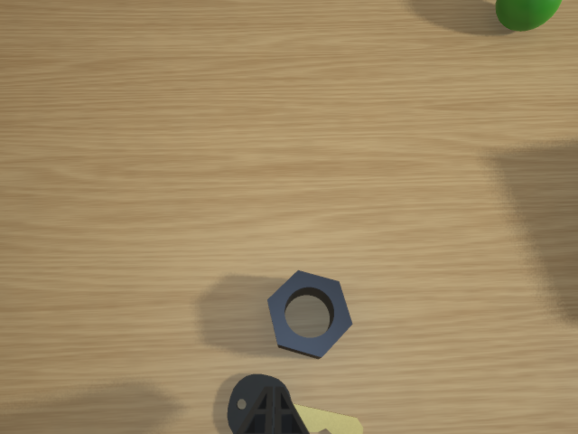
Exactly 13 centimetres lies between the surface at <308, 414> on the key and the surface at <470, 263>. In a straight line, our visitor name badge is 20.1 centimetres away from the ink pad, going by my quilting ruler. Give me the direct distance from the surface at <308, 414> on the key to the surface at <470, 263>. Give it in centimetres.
It's 13 centimetres.
